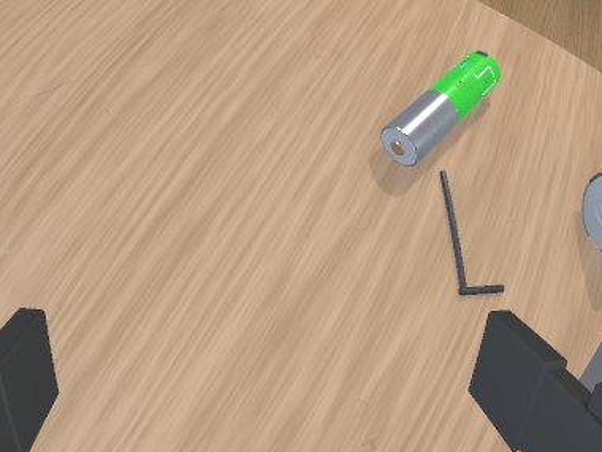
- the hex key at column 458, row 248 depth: 165mm
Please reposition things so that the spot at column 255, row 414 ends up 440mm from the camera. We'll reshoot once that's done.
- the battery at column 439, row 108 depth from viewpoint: 169mm
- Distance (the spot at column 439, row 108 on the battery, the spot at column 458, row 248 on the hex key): 52mm
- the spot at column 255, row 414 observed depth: 140mm
